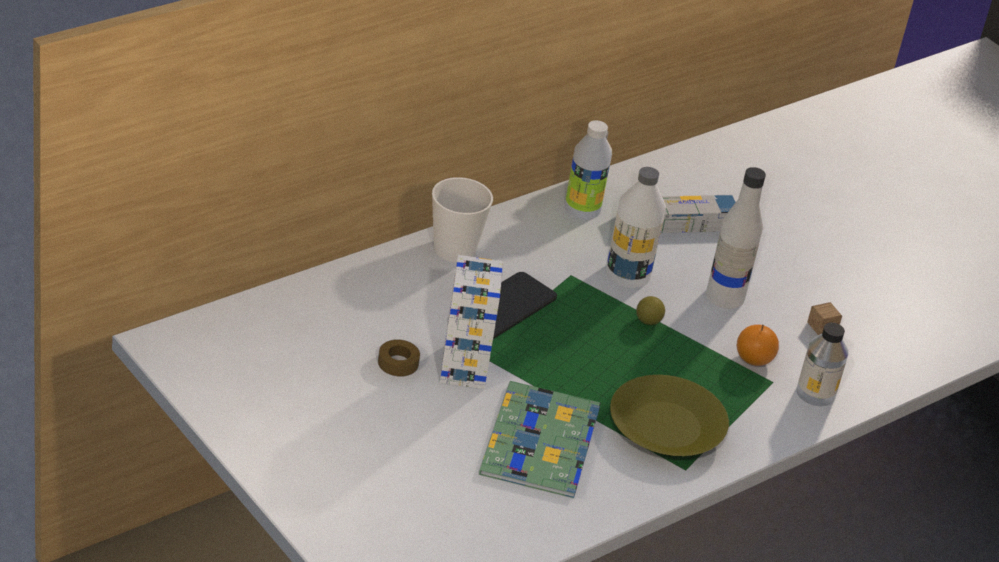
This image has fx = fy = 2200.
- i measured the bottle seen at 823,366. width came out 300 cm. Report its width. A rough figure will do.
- It looks closer to 6 cm, so I'd double-check that 300 cm.
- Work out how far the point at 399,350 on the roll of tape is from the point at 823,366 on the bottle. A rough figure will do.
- 60 cm
